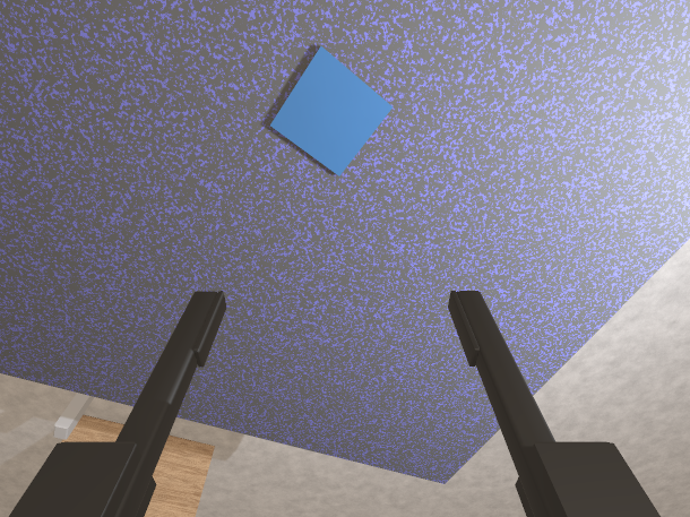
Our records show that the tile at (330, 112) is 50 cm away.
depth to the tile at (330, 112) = 50 cm
